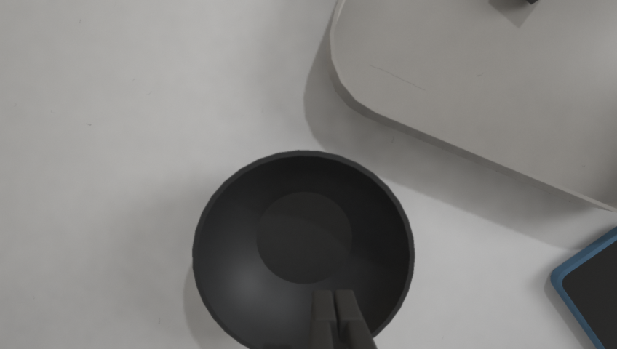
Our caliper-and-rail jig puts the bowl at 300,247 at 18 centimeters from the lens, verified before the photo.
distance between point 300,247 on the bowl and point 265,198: 4.3 centimeters
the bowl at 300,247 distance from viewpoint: 18 centimeters
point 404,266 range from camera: 15 centimeters
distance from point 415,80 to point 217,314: 18.9 centimeters
